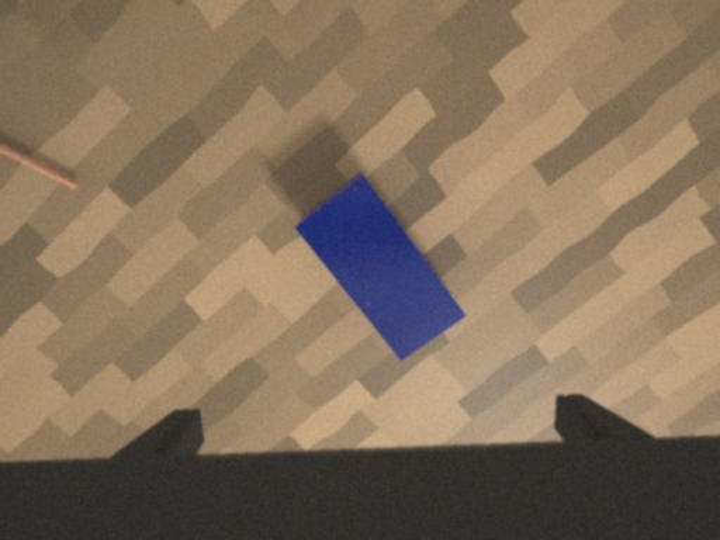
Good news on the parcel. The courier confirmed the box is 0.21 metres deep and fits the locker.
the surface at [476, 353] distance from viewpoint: 0.277 metres.
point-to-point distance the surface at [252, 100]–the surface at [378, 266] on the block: 0.106 metres.
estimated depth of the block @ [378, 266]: 0.226 metres.
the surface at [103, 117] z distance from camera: 0.237 metres.
